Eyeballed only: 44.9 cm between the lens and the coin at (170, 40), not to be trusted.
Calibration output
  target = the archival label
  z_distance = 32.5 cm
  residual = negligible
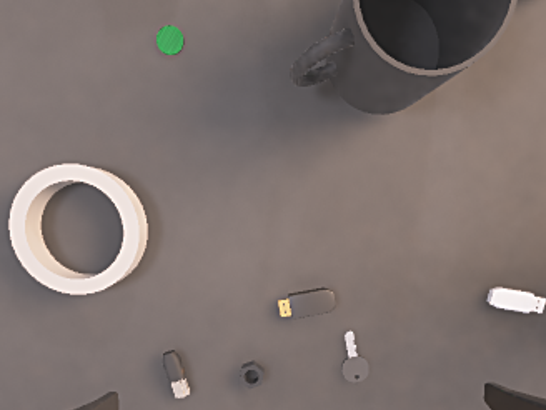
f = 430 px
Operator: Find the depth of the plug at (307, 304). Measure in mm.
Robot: 343
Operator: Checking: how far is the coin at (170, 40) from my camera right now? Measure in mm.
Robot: 350
